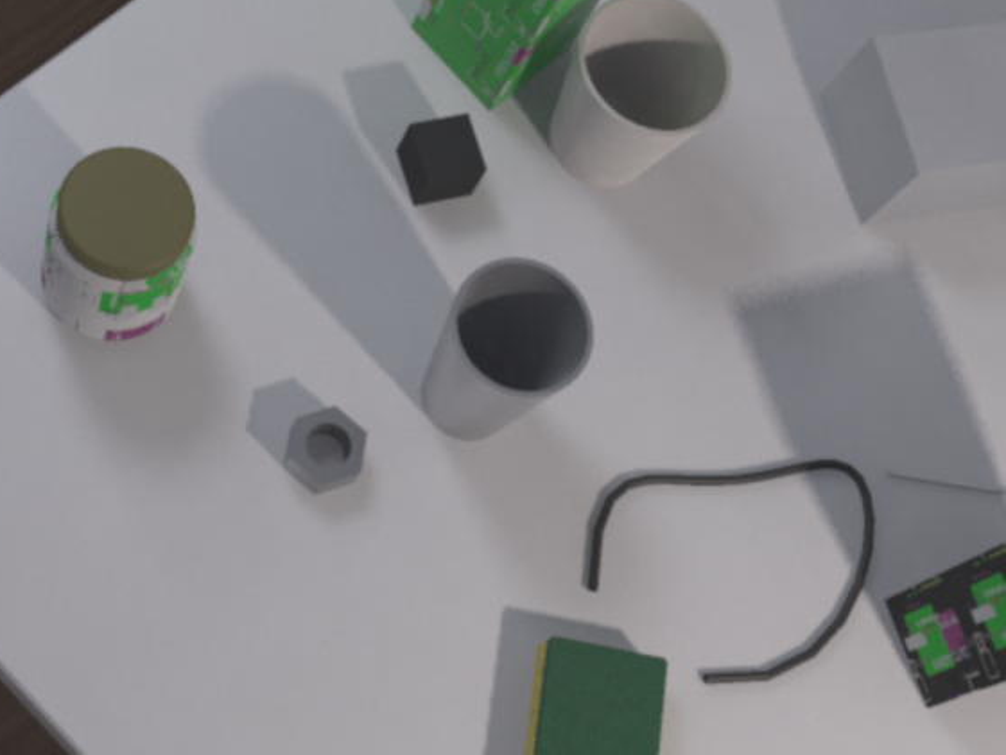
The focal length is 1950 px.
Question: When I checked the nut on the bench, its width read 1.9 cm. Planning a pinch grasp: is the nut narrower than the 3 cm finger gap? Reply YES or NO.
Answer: YES

